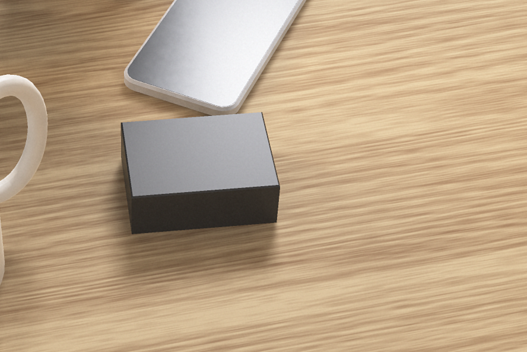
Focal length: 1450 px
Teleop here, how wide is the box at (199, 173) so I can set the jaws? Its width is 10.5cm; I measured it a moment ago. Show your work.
True size: about 10.5 cm (as stated)
So the width is 10.5 cm.
